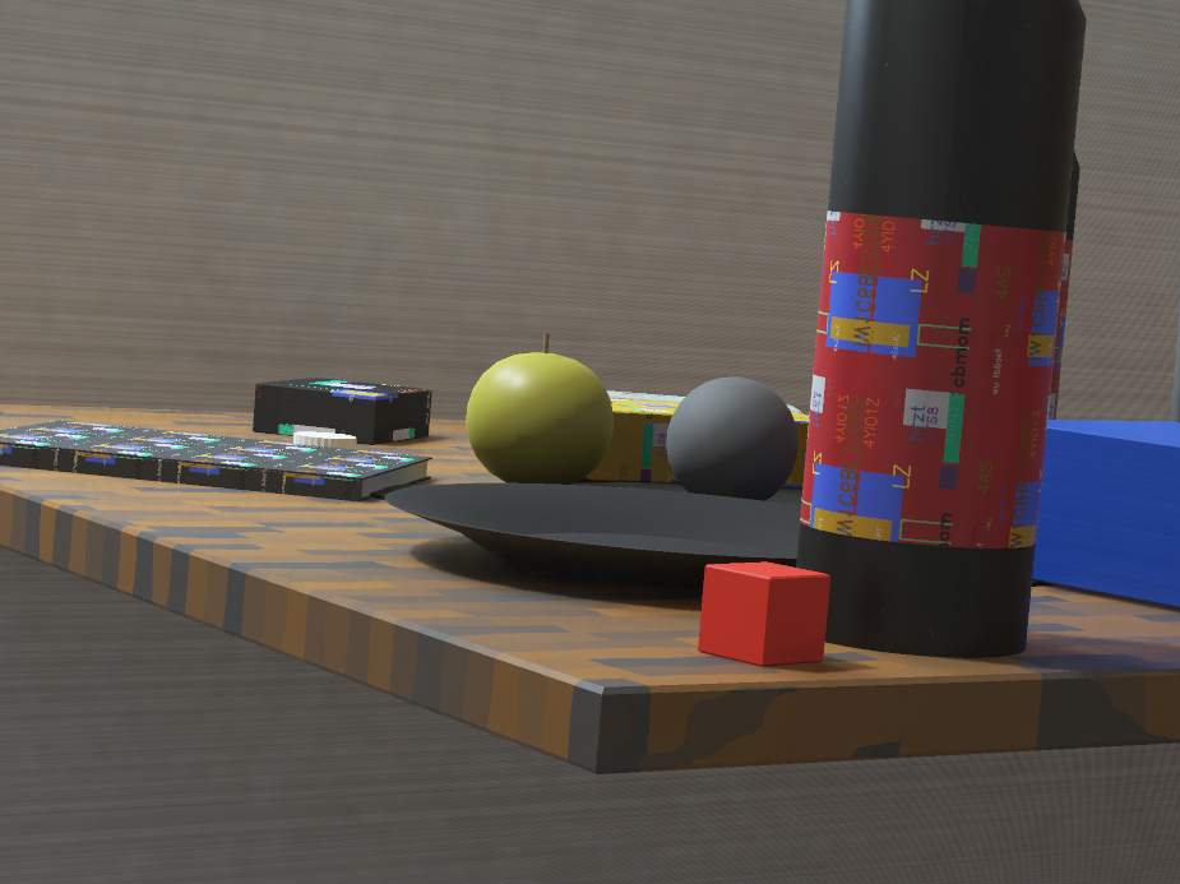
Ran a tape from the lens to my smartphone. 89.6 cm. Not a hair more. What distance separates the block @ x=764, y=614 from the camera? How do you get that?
True size ≈ 4.3 cm
Endpoints: (702, 609), (825, 619)
Size in the image = √((825 − 702)² + (619 − 609)²) = 123 px
Focal length ≈ 2910 px
Depth = focal length × true size ÷ size in the image = 2910 × 4.3 ÷ 123 = 101.7 cm
